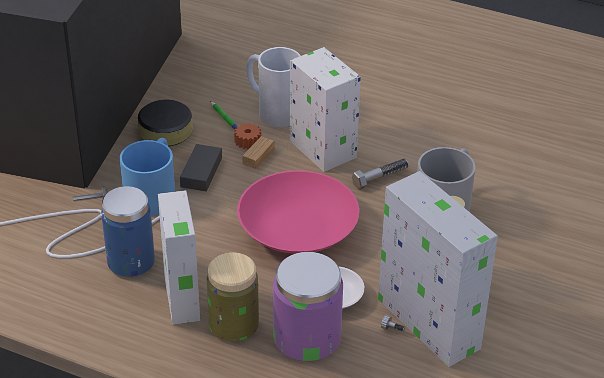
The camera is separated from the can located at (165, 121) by 2.01 m.
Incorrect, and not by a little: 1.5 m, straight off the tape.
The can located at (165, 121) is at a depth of 1.5 m.
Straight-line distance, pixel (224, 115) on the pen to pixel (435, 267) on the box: 0.44 m.
